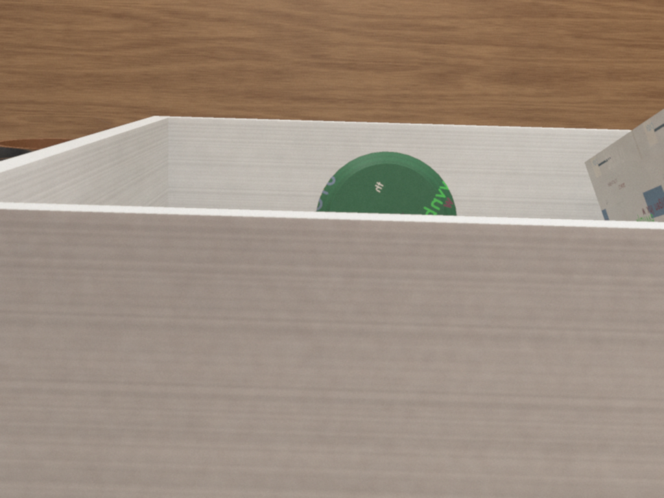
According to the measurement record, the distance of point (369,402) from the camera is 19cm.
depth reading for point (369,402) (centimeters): 19
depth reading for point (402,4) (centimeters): 73.1
